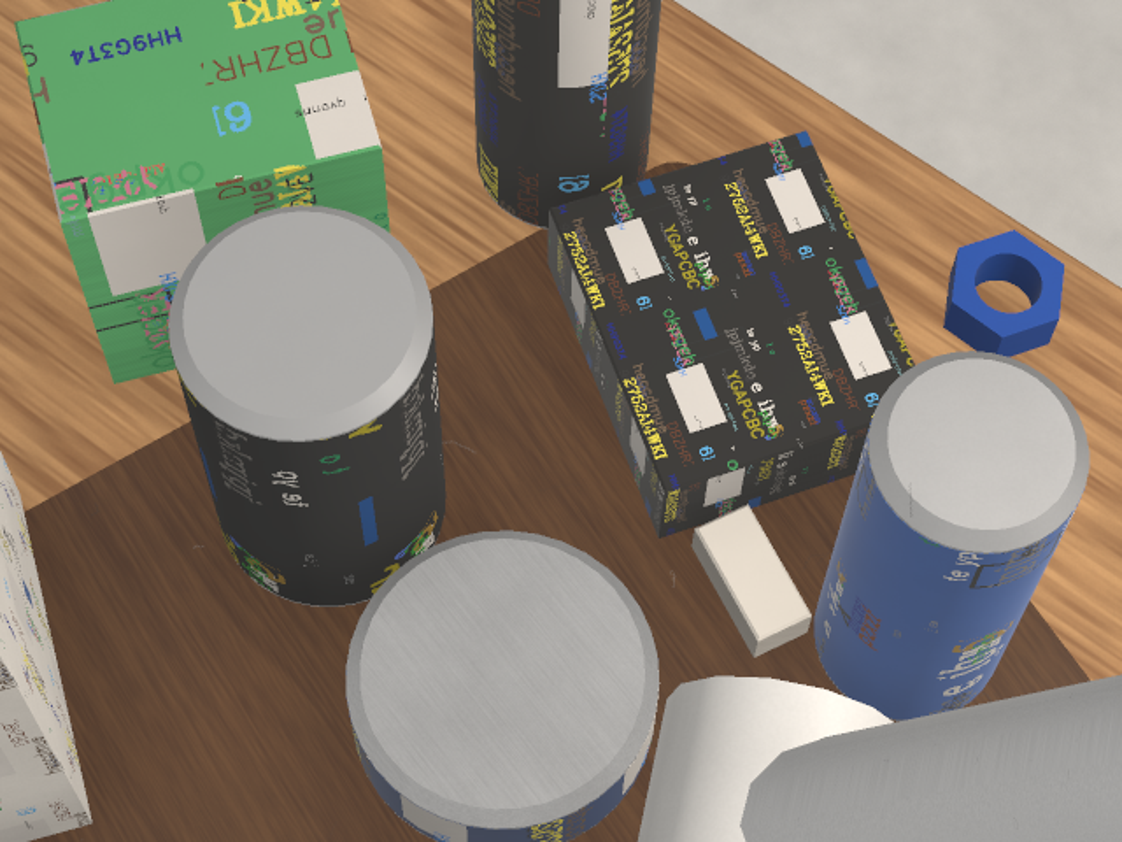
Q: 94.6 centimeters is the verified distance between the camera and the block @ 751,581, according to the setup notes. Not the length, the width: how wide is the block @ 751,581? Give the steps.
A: Depth ≈ 94.6 cm (as stated)
Edge pixels: (721, 597), (781, 563)
Size in the image = √((781 − 721)² + (597 − 563)²) = 69 px
Focal length ≈ 2530 px
Actual size = depth × size in the image ÷ focal length = 94.6 × 69 ÷ 2530 = 2.6 cm
